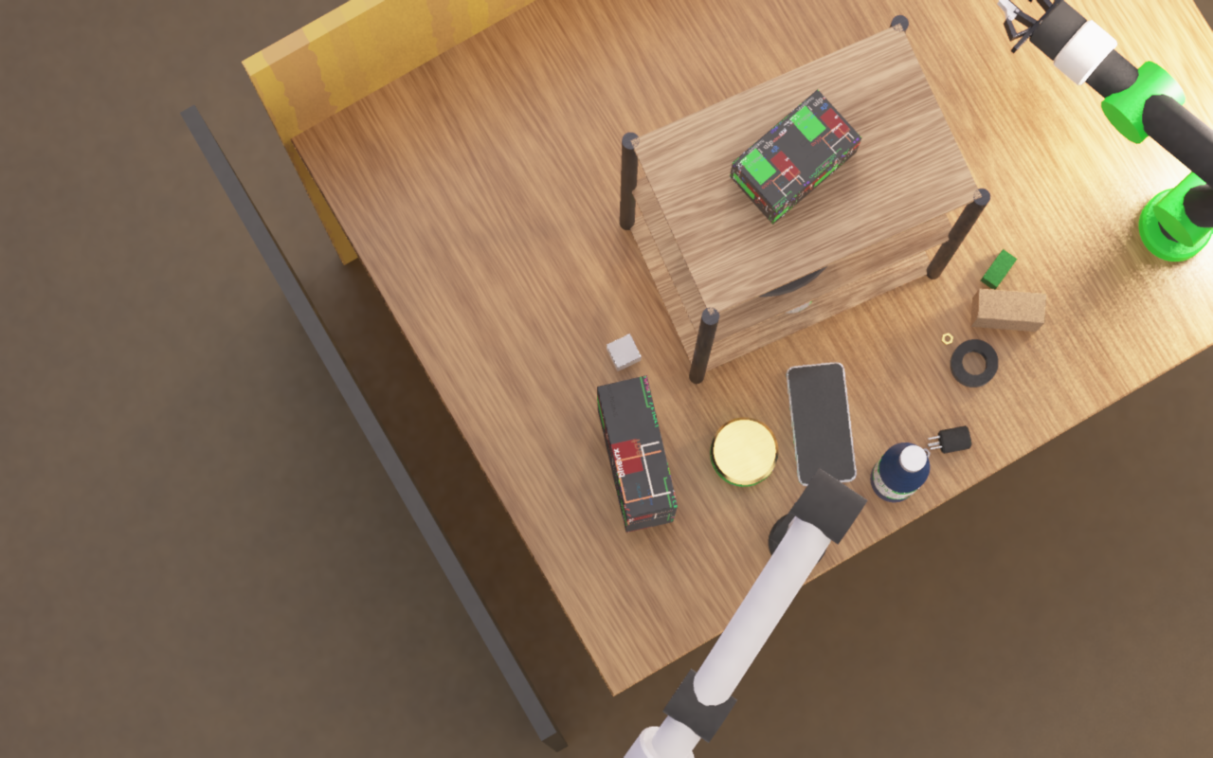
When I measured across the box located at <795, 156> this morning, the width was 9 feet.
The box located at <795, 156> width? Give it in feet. 9 feet can't be right. It looks like about 0.3 feet.
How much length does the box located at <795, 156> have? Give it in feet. 0.4 feet.
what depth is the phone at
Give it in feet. 11.8 feet.
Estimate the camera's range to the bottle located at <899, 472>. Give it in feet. 11.2 feet.
